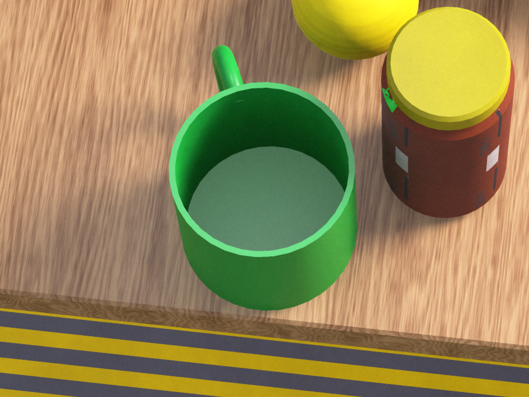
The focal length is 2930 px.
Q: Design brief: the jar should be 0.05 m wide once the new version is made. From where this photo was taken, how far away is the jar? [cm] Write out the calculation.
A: True size: about 6.3 cm
Edge pixels: (381, 112), (511, 112)
Apparent size = 511 - 381 = 130 px
Depth = focal length * true size / apparent size = 2930 * 6.3 / 130 = 142.0 cm
